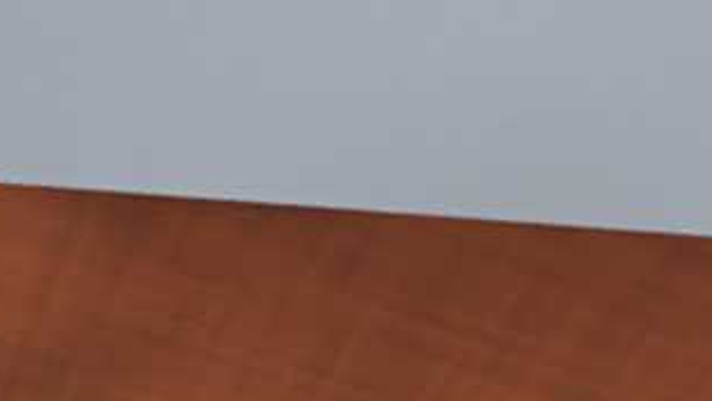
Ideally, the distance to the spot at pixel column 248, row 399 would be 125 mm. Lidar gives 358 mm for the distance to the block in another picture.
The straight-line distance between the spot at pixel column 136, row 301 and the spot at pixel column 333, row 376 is 33 mm.
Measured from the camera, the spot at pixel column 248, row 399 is 202 mm away.
